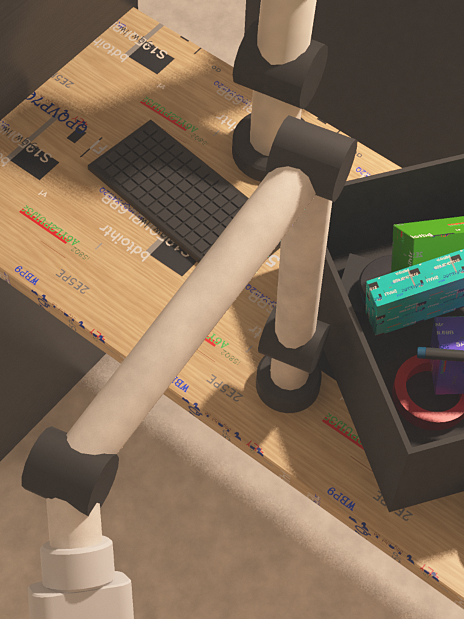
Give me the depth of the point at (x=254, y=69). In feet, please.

5.7 ft.

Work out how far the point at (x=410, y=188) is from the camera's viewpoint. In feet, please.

5.7 ft.

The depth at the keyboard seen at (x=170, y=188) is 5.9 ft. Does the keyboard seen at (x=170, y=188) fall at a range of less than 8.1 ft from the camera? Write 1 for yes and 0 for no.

1

